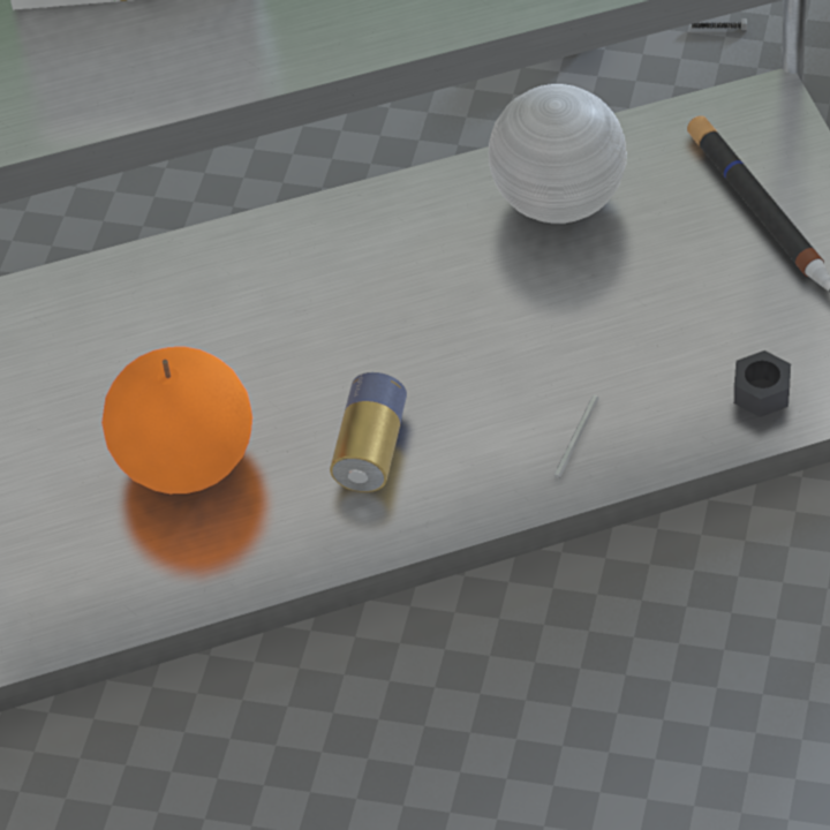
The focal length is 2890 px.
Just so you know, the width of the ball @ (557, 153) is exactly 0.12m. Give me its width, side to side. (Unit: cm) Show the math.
Real size = 12.0 cm (given)
So the width is 12.0 cm.
